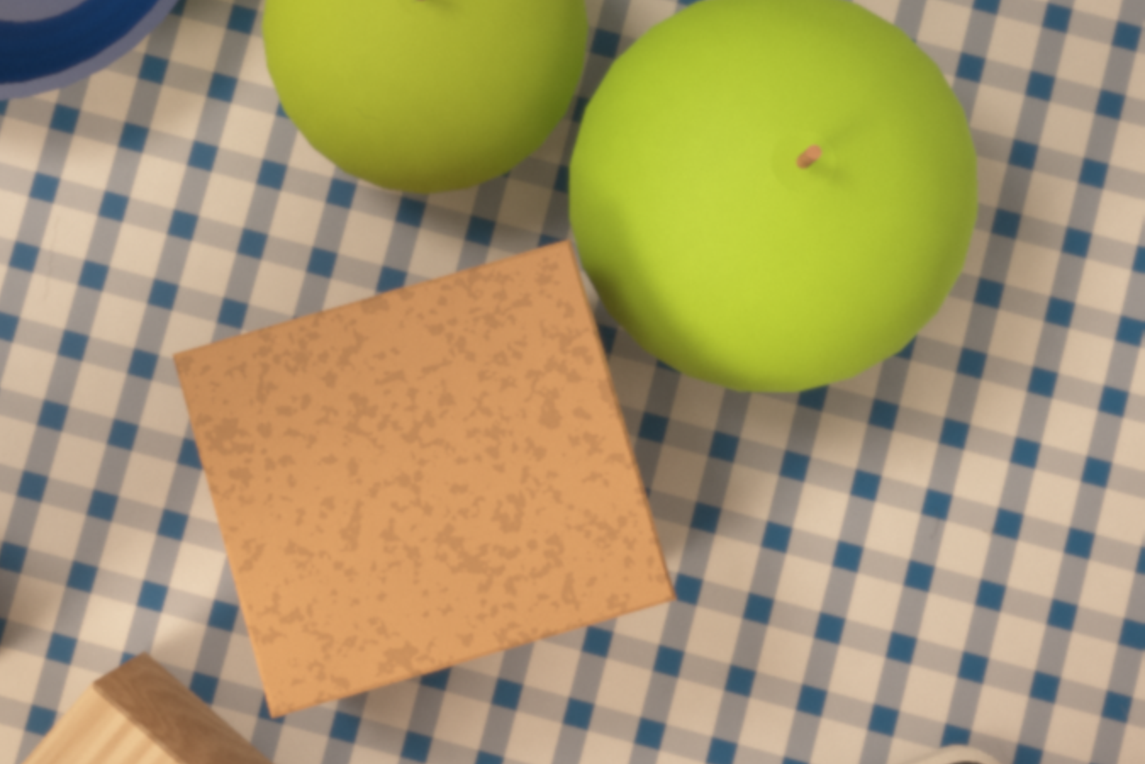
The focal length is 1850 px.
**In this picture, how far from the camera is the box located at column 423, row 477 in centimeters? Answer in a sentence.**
The distance between the lens and the box located at column 423, row 477 is 31.5 cm.

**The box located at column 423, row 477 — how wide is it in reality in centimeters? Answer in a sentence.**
For the box located at column 423, row 477, the width is 7.1 cm.

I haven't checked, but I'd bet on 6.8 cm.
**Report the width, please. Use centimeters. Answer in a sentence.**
In reality, the box located at column 423, row 477 is 7.1 cm wide.

